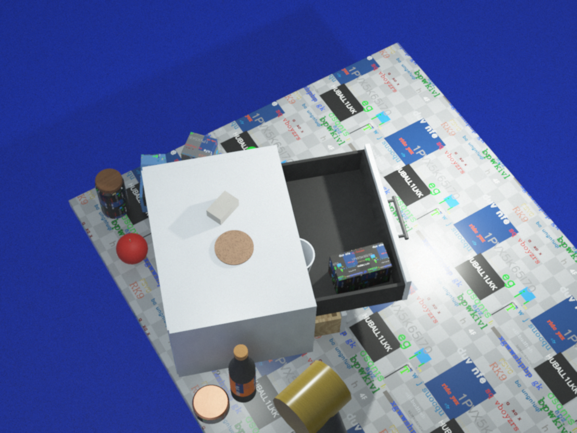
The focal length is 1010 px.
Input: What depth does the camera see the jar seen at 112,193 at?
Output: 2.47 m
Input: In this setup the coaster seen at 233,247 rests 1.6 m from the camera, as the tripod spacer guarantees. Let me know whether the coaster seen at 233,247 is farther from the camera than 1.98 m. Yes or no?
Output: no
